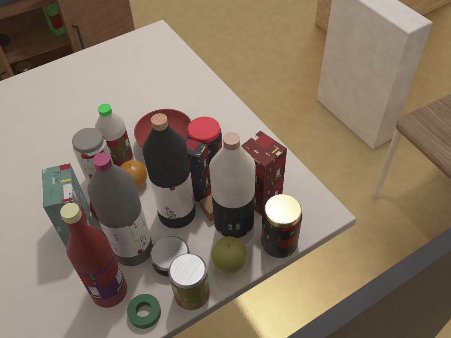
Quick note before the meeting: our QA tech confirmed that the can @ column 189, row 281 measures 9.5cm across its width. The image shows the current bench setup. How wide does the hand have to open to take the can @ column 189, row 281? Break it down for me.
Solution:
True size = 9.5 cm (from the question)
So the width is 9.5 cm.
